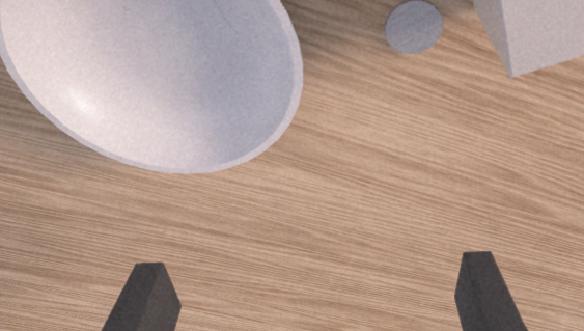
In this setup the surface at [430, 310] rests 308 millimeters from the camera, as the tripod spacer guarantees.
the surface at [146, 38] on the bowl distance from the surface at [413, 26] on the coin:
99 millimeters
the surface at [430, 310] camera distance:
308 millimeters
